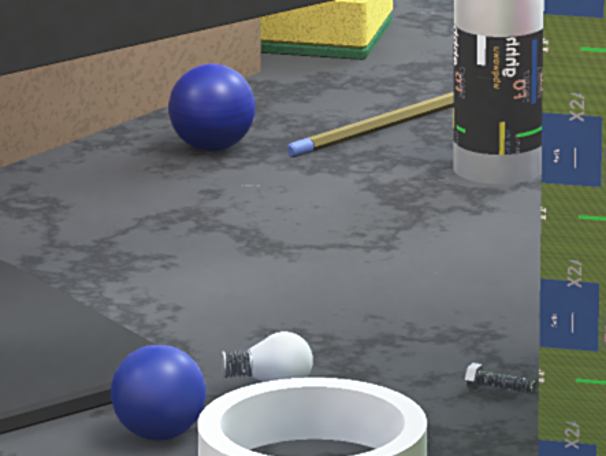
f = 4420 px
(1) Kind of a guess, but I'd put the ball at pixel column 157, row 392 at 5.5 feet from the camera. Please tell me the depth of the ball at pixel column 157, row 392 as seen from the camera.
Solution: Close to 6 feet.
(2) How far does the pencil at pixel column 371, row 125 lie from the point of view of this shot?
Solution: About 7.2 feet.
